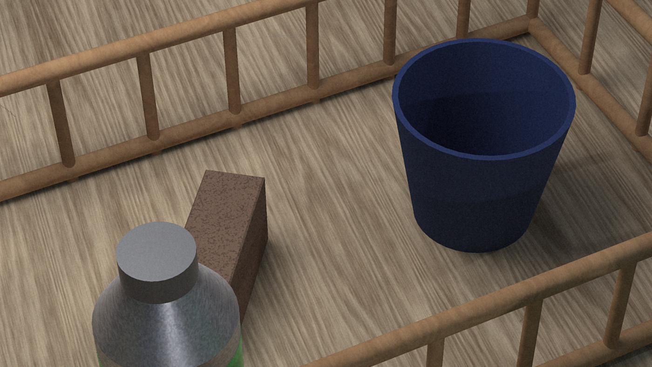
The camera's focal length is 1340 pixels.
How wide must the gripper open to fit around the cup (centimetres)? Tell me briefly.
8 centimeters, roughly.
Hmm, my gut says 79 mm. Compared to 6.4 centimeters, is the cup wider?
Yep
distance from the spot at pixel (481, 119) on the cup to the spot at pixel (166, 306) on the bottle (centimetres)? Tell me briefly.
Around 24.3 centimeters.
